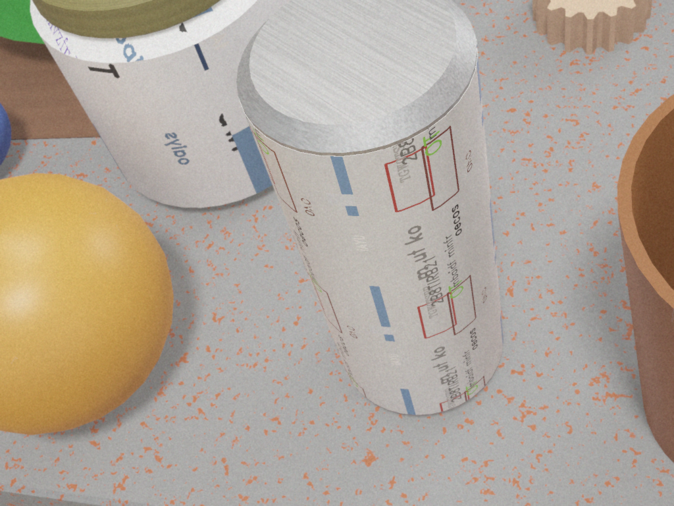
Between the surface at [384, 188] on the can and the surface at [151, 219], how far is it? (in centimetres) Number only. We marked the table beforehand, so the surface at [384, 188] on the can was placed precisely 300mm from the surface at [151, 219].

30

